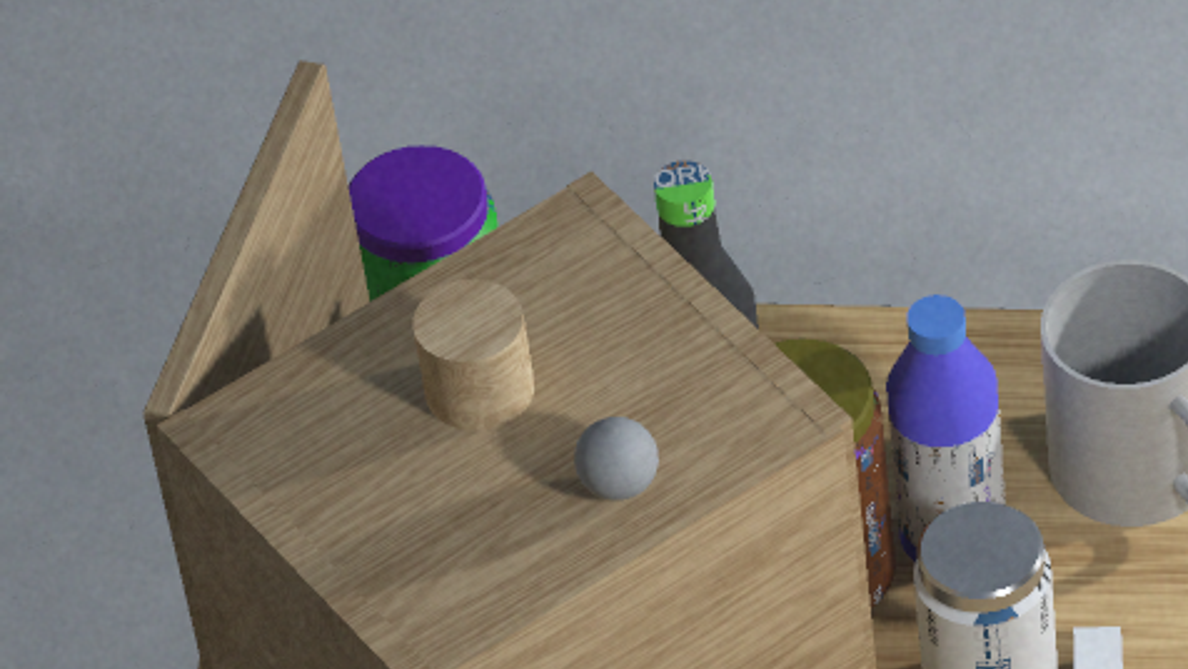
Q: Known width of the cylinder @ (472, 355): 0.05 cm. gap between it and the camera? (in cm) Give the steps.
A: 0.05 cm can't be right, so I'll go by the picture.
Actual size ≈ 5.2 cm
Opposite edges: (419, 364), (527, 345)
Size in pixels = √((527 − 419)² + (364 − 345)²) = 110 px
Focal length ≈ 6330 px
Depth = focal length × actual size / size in pixels = 6330 × 5.2 / 110 = 299.2 cm
